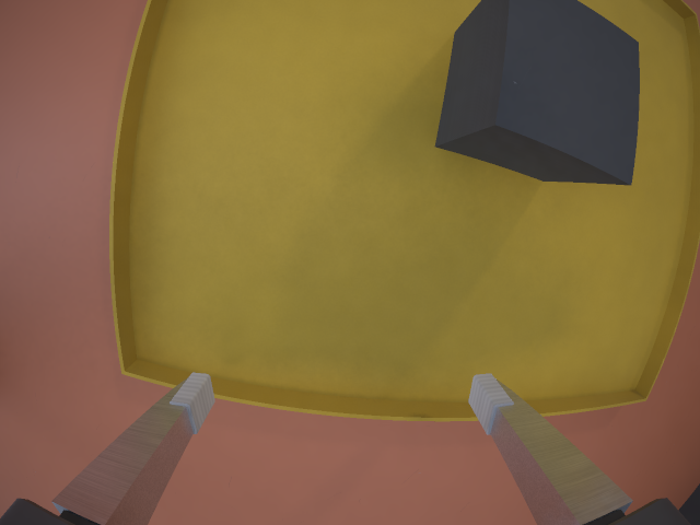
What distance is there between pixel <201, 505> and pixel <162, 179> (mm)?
206
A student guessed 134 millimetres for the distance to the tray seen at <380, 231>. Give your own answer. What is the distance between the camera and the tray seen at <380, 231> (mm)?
129
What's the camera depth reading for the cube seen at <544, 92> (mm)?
69
